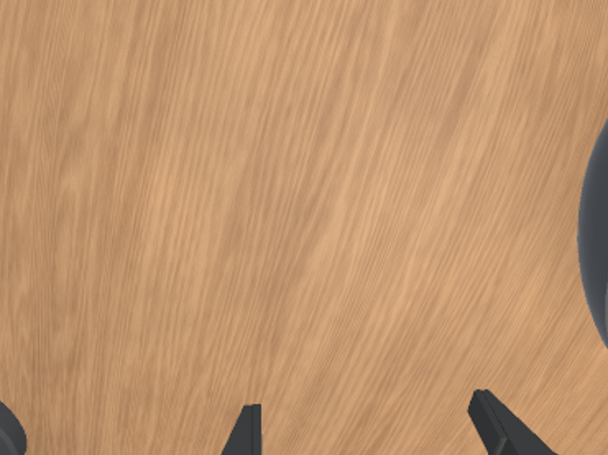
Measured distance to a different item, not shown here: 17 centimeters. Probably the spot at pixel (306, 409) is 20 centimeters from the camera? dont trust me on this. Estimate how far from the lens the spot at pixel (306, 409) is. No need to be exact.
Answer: approx. 27 centimeters
